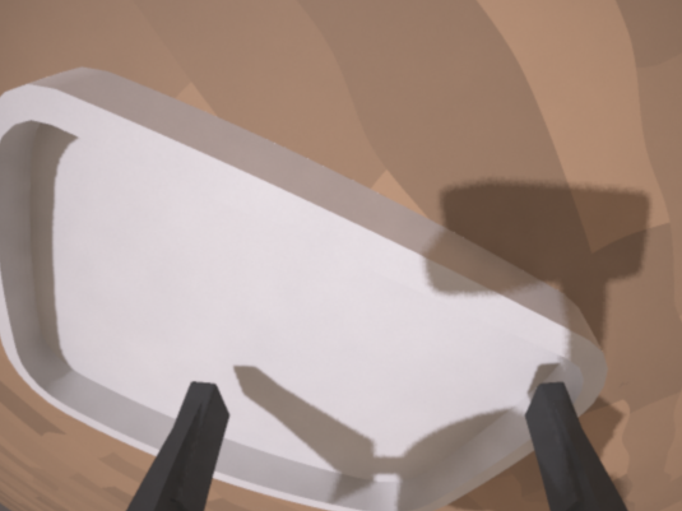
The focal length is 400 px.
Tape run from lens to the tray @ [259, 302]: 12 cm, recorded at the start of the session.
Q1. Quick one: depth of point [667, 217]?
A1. 9.5 cm

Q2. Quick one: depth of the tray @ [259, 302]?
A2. 12 cm

